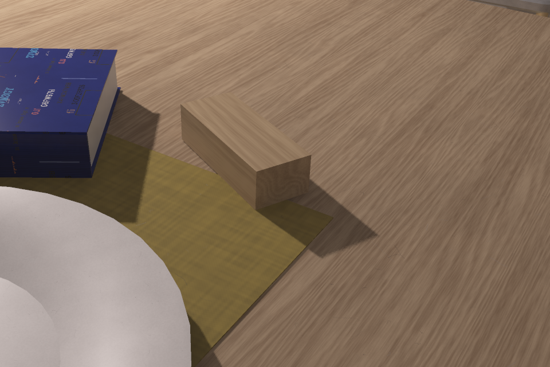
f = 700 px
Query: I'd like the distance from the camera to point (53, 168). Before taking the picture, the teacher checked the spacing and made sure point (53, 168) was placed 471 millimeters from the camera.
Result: 471 millimeters
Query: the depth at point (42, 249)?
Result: 392 millimeters
